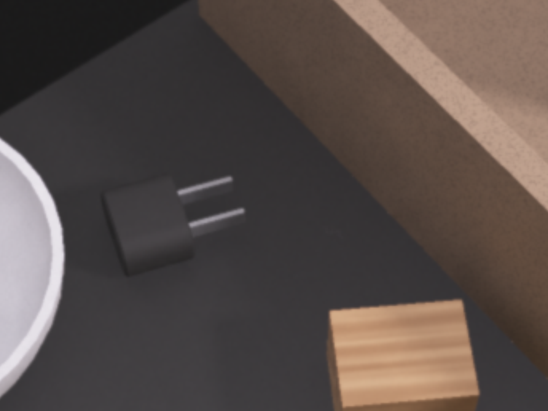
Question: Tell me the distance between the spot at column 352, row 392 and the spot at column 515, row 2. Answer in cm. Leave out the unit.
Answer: 17.7

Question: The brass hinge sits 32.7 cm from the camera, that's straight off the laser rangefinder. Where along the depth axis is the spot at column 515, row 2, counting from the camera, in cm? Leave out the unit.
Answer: 56.6

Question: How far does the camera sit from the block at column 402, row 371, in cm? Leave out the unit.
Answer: 46.1

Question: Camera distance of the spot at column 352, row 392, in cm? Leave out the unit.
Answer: 45.7

